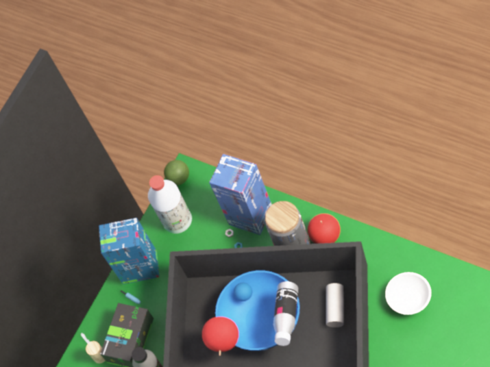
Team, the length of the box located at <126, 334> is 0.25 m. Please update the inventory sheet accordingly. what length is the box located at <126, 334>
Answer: 0.25 m.
